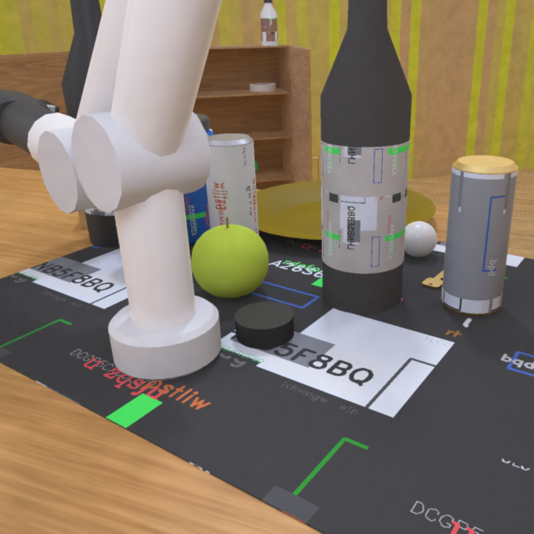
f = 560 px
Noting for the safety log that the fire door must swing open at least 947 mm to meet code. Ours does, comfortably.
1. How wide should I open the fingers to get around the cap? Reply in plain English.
My estimate is 47 mm.
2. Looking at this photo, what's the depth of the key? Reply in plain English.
Roughly 561 mm.
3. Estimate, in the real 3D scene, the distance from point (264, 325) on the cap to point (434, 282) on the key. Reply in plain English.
About 195 mm, straight-line.
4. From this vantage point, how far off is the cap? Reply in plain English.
Looks like 454 mm.
